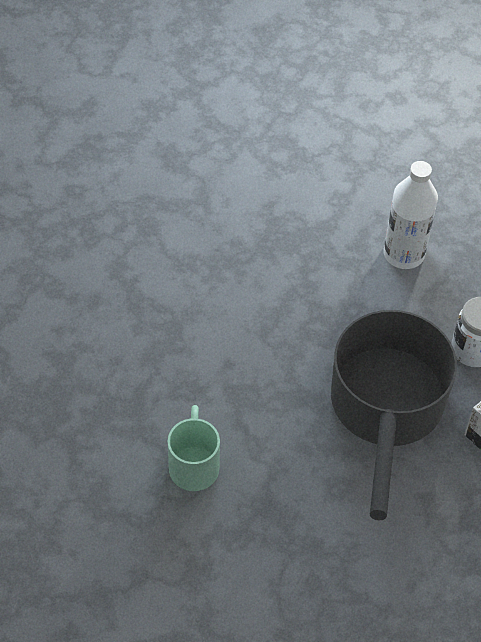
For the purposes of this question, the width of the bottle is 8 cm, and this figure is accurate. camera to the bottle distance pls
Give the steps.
Real size ≈ 8.0 cm (from the question)
Endpoints: (390, 210), (433, 219)
Size in the image = sqrt((433 - 390)^2 + (219 - 210)^2) = 44 px
Focal length ≈ 1330 px
Depth = focal length * real size / size in the image = 1330 * 8.0 / 44 = 241.8 cm
